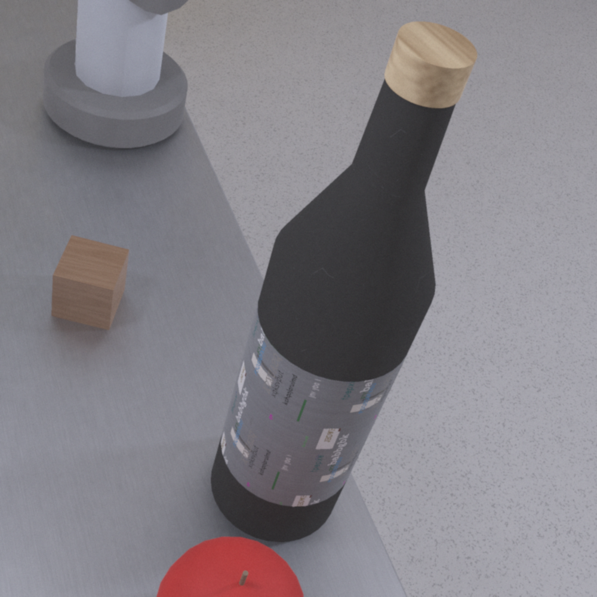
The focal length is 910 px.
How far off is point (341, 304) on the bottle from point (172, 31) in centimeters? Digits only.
181.3

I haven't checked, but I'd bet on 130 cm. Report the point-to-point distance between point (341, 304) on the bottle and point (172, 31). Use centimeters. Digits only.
181.3

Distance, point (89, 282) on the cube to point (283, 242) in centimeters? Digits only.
20.9

